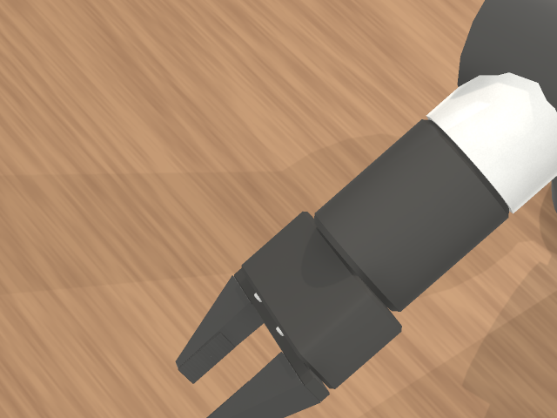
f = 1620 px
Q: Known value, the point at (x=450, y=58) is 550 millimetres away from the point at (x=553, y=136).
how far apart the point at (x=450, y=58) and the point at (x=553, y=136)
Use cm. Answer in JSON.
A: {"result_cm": 55}
